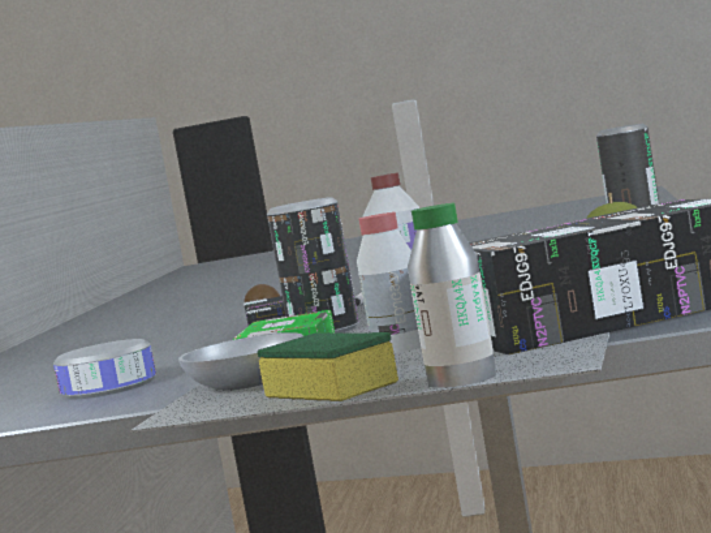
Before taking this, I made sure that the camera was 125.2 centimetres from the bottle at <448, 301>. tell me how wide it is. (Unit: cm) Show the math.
Depth ≈ 125.2 cm (as stated)
Endpoints: (413, 301), (482, 289)
Size in pixels = √((482 - 413)² + (301 - 289)²) = 70 px
Focal length ≈ 1440 px
Real size = depth · size in pixels / focal length = 125.2 · 70 / 1440 = 6.1 cm
